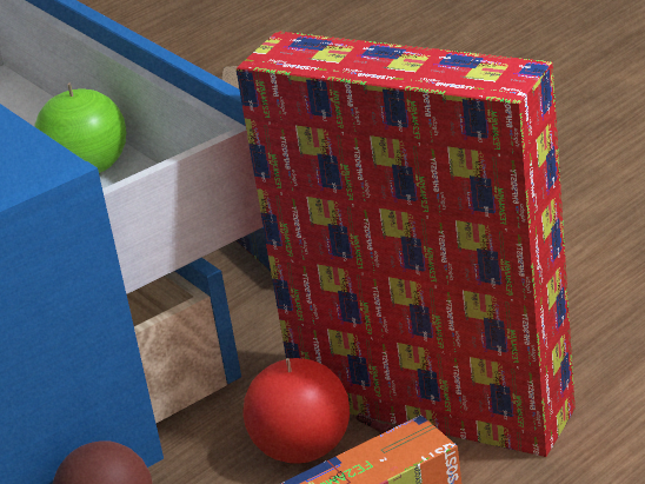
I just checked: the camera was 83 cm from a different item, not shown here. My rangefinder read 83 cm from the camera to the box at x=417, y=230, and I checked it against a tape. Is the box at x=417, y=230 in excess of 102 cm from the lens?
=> No
